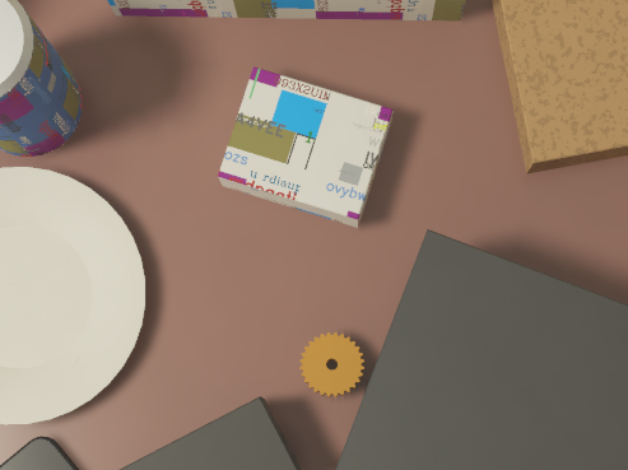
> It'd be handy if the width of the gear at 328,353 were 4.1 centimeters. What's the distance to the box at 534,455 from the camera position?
64.7 centimeters
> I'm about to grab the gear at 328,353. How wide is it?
3.4 centimeters
